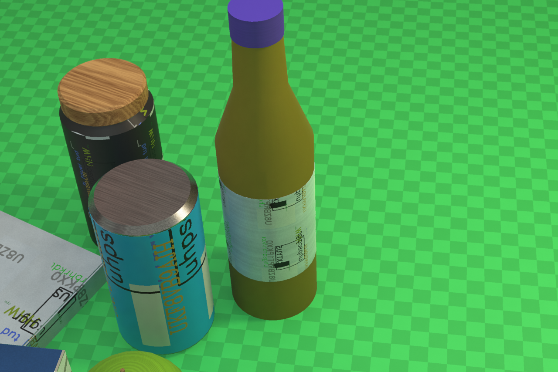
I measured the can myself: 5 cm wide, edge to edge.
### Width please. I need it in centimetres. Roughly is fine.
5

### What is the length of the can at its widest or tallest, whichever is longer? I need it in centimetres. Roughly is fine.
10

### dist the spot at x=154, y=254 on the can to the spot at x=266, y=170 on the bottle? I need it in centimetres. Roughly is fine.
6

